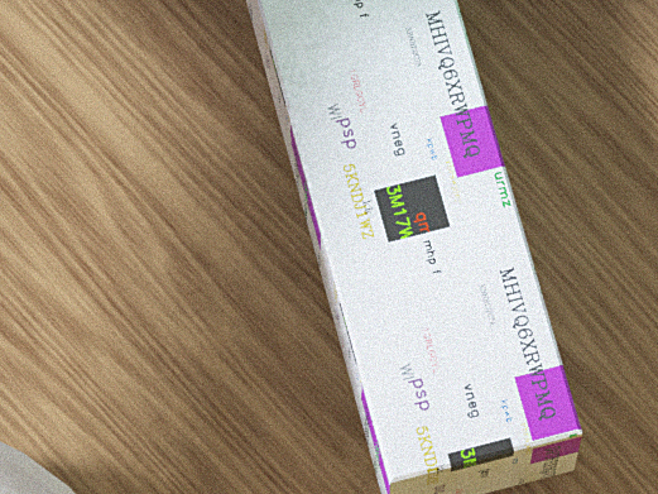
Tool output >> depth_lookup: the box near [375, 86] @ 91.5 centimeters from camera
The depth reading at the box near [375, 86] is 91.5 centimeters.
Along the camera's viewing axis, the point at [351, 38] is 91.8 centimeters out.
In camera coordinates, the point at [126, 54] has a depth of 95.5 centimeters.
